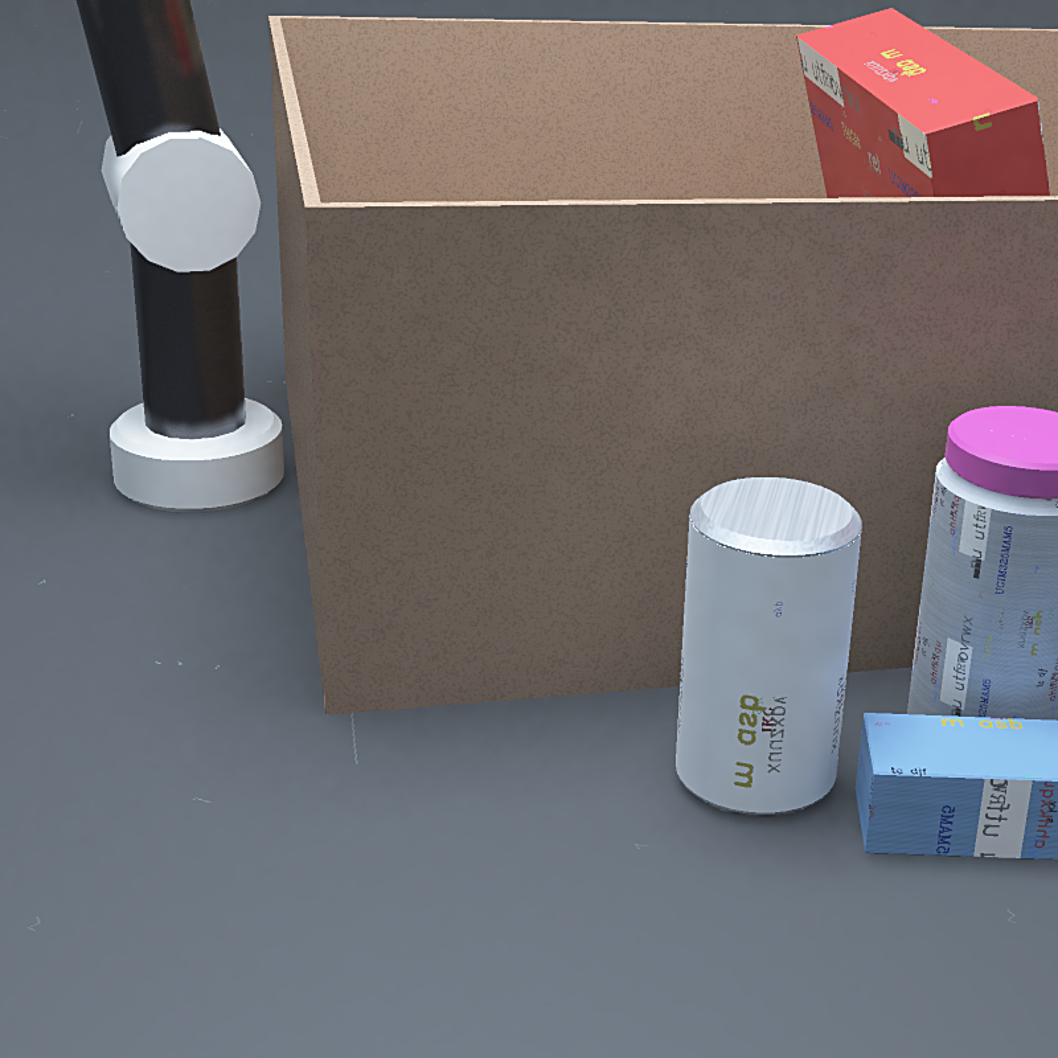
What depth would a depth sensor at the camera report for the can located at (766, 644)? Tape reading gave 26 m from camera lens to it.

Roughly 26.5 inches. The 26 m figure must have the wrong number or unit.

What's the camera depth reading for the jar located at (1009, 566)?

27.7 inches

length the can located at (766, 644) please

5.3 inches

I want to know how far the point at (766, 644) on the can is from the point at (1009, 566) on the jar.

4.1 inches

